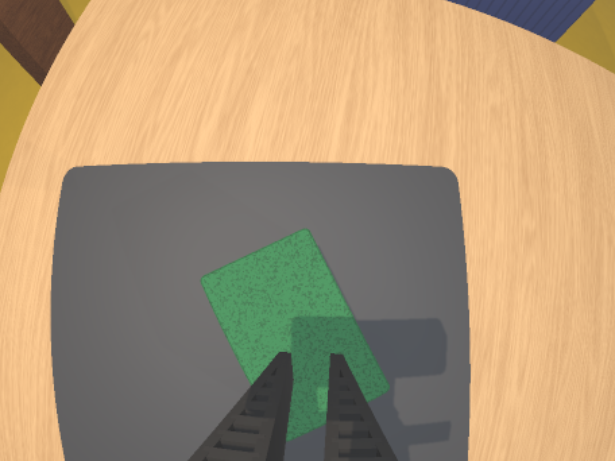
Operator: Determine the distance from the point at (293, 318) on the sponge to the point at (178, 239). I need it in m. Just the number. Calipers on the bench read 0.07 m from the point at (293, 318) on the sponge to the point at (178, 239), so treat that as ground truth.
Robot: 0.07
